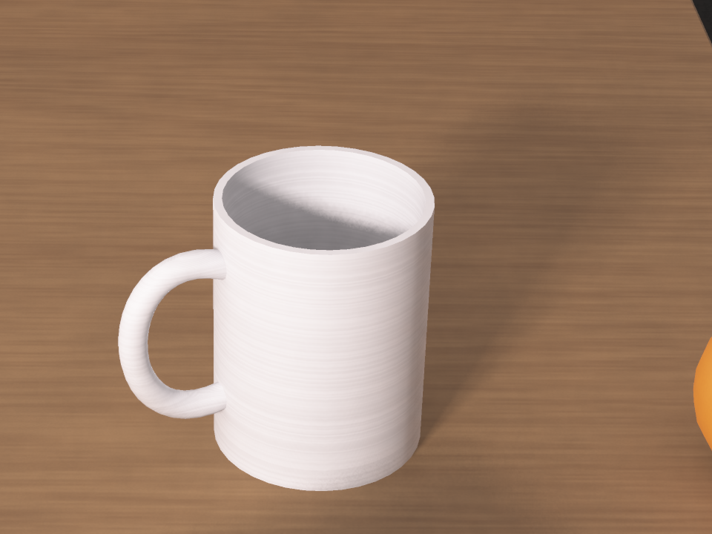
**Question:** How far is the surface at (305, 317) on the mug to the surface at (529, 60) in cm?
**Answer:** In the real scene, the surface at (305, 317) on the mug and the surface at (529, 60) are separated by 37.8 cm, point to point.

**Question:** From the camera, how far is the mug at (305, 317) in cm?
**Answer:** The distance between the lens and the mug at (305, 317) is 65.9 cm.

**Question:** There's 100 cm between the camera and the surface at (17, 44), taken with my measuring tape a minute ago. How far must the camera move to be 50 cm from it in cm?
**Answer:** Going by the figure you gave, it's 50 cm.

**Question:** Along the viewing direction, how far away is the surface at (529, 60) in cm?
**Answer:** The distance from the camera to the surface at (529, 60) is 100.4 cm.

